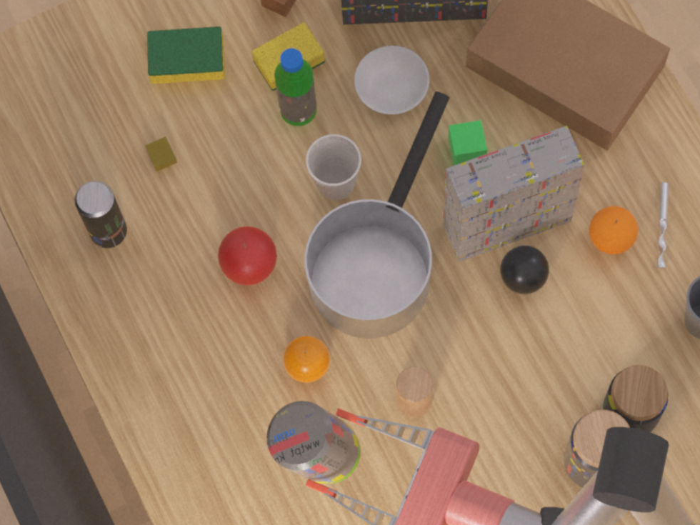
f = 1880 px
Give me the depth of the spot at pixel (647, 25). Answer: approx. 3.51 m
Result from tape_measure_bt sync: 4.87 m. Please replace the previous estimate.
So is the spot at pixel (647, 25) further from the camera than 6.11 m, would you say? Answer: no
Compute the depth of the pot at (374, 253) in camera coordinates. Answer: approx. 3.62 m
